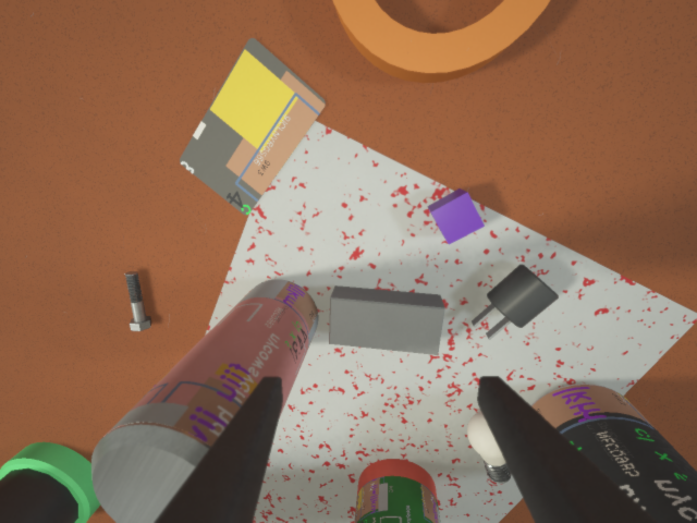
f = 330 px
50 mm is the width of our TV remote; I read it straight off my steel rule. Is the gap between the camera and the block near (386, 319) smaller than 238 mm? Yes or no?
yes
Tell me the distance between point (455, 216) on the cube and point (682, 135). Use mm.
About 124 mm, straight-line.
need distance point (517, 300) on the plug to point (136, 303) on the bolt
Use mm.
251 mm
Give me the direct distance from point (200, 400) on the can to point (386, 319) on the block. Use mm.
Close to 116 mm.
